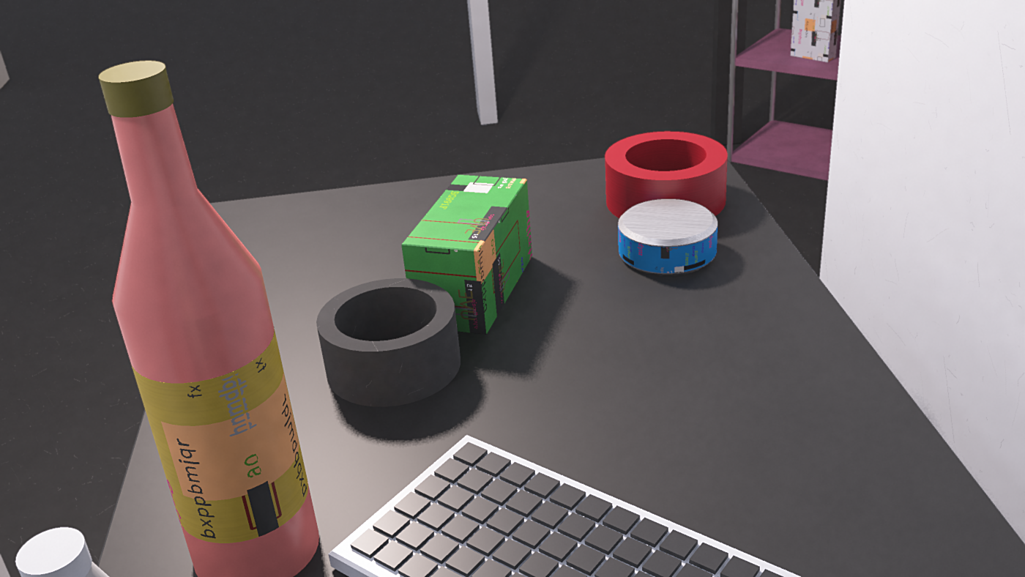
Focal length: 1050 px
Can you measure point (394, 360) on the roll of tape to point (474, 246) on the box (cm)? 11.5 cm
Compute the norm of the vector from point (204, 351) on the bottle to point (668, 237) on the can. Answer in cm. 45.5 cm
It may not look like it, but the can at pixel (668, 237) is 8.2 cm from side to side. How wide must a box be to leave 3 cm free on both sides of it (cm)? 14.2 cm
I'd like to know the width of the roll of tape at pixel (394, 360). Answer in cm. 9.8 cm
